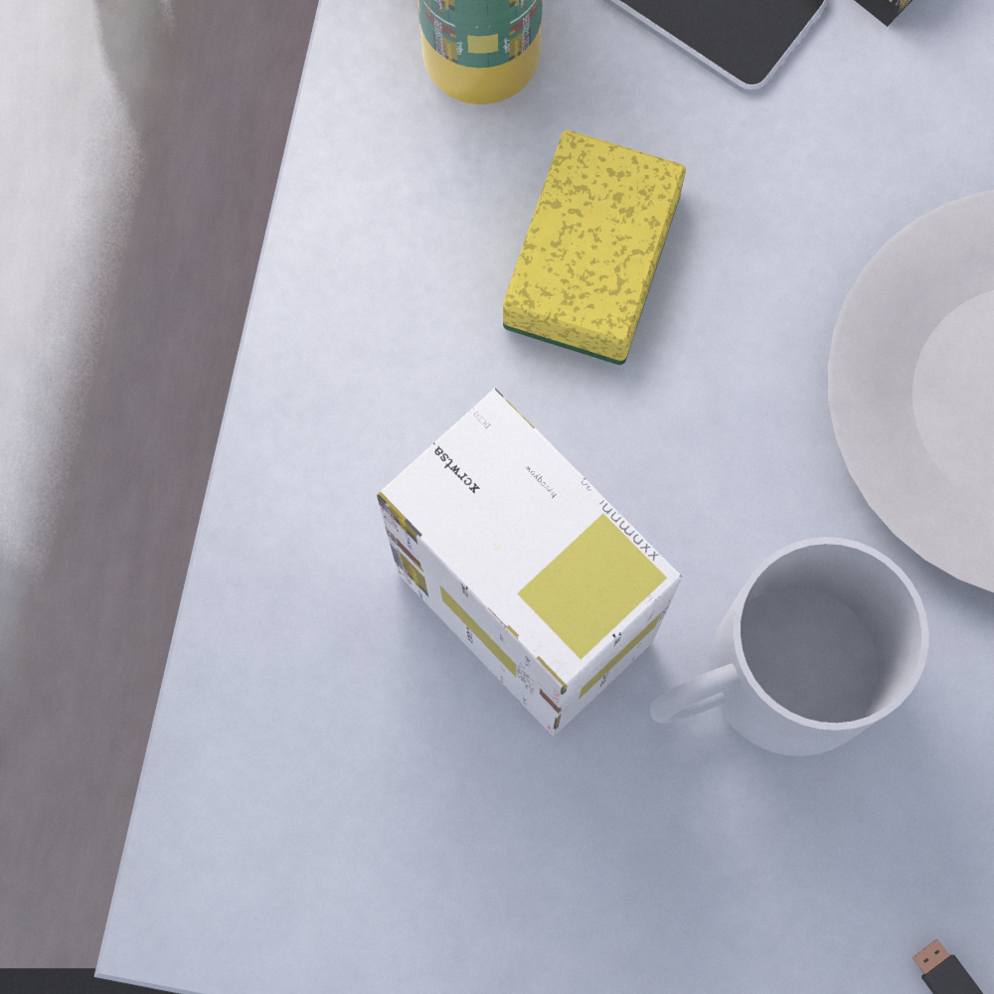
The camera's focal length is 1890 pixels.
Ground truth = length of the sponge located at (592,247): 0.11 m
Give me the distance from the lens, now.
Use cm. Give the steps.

True size = 11.0 cm (your figure)
Edges: (559, 346), (625, 147)
Apparent size = sqrt((625 - 559)^2 + (346 - 147)^2) = 210 px
Depth = focal length * true size / apparent size = 1890 * 11.0 / 210 = 99.0 cm
